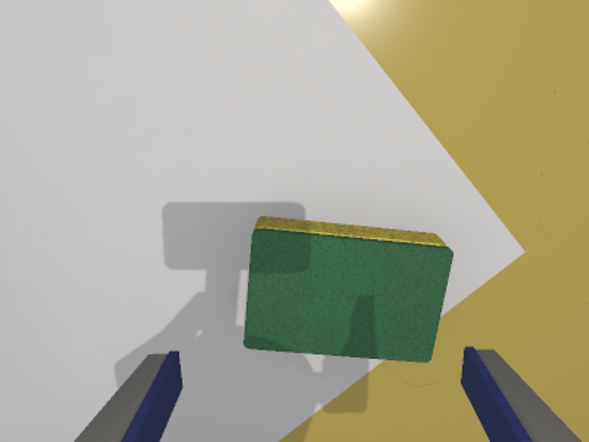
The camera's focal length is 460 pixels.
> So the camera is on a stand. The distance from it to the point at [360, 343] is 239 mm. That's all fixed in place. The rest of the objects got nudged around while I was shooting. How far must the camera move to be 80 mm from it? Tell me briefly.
It works out to 159 mm.
